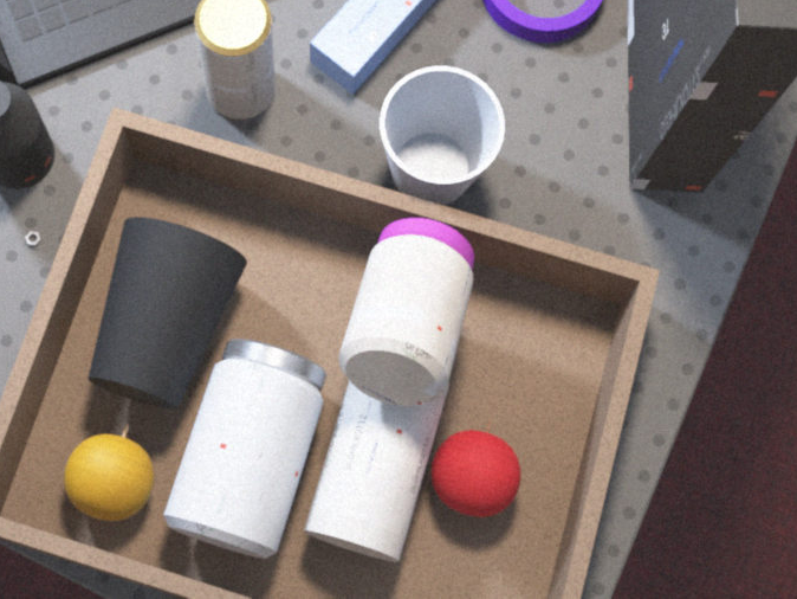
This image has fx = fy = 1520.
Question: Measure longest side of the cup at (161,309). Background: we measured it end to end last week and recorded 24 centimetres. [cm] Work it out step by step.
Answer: Actual span = 24.0 cm (your figure)
So the length is 24.0 cm.
